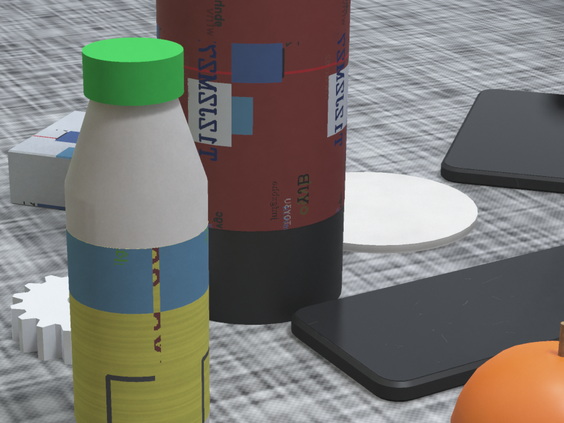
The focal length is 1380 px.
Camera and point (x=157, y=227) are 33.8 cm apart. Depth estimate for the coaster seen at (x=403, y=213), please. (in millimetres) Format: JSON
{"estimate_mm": 544}

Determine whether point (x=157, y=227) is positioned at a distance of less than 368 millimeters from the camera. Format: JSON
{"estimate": true}

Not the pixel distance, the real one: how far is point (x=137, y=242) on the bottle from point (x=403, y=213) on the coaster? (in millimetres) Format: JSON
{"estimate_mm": 222}

